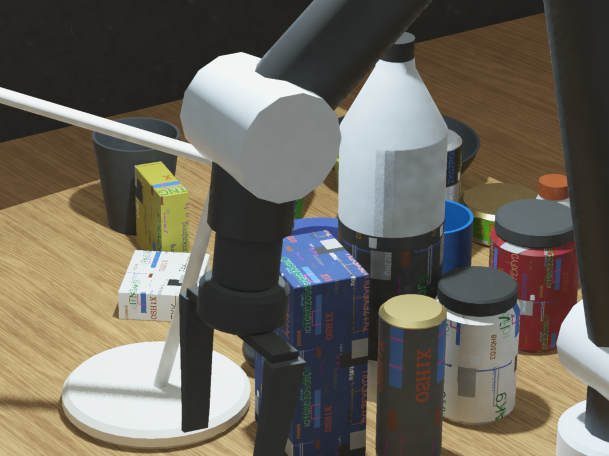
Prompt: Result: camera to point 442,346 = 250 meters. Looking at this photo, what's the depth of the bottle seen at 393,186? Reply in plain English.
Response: Depth: 1.66 meters.

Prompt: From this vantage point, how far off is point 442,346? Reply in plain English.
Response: That 250 meters doesn't fit this picture. I'd estimate 1.62 meters.

